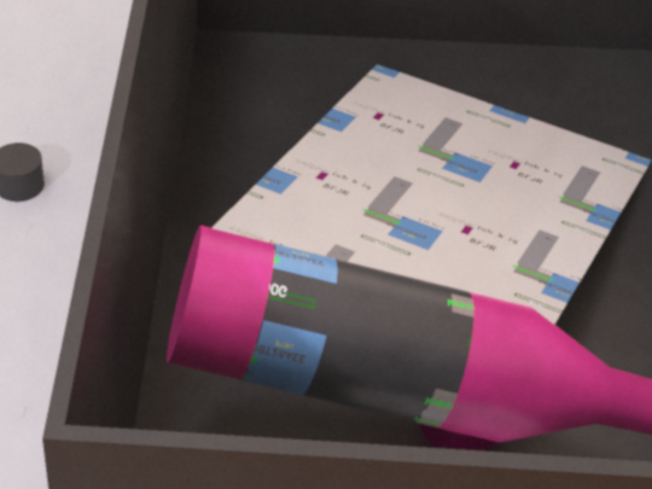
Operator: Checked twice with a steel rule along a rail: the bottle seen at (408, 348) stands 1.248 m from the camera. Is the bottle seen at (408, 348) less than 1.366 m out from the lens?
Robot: Yes.
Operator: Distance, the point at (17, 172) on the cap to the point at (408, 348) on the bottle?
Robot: Approx. 0.525 m.
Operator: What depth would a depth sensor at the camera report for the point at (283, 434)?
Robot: Approx. 1.424 m.
